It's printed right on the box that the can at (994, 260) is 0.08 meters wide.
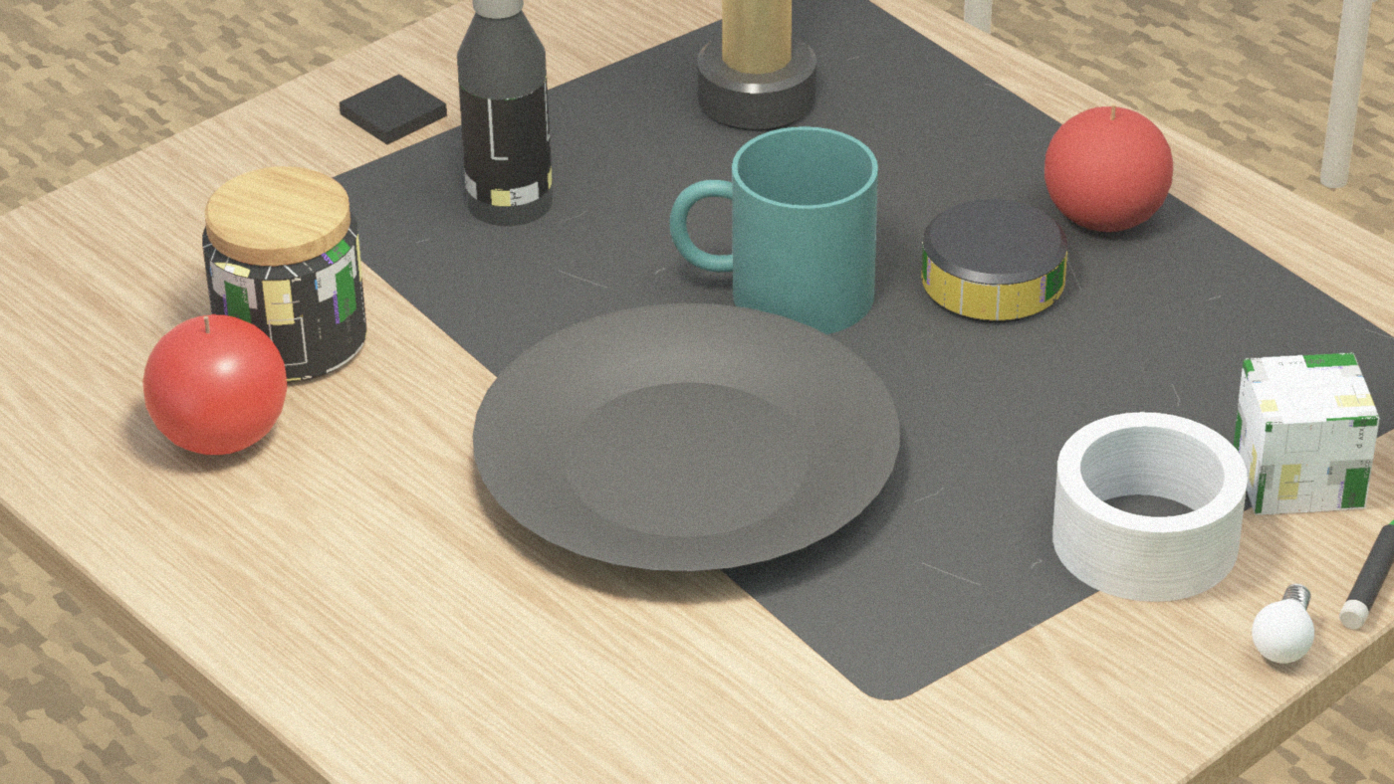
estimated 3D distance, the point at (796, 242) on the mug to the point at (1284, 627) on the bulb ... 0.36 meters
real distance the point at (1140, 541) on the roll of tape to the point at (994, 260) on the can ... 0.25 meters
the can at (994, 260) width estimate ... 0.08 meters
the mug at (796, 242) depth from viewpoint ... 1.73 meters
